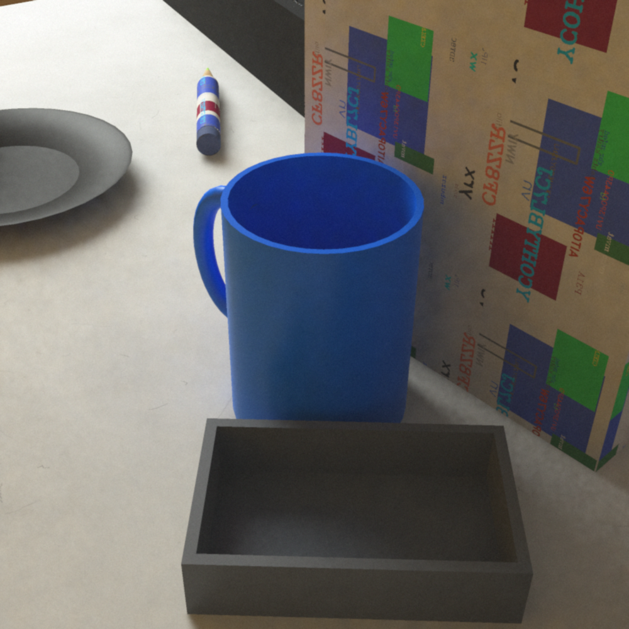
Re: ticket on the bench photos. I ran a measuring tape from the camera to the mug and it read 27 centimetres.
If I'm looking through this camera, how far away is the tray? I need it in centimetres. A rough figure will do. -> 29
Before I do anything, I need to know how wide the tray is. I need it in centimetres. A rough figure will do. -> 6
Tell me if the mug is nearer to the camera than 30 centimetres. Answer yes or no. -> Yes
